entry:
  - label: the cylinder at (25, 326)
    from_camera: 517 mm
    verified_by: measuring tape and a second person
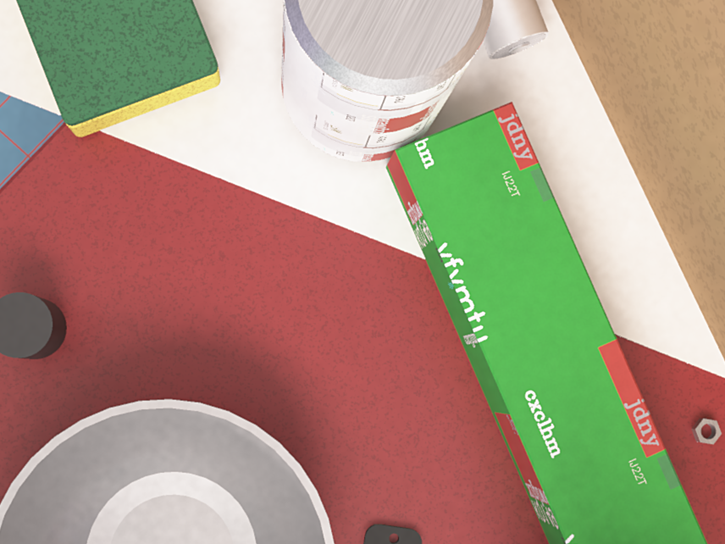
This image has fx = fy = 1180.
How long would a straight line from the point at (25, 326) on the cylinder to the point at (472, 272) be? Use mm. The segment joining the point at (25, 326) on the cylinder and the point at (472, 272) has a length of 197 mm.
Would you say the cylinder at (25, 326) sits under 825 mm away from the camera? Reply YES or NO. YES.
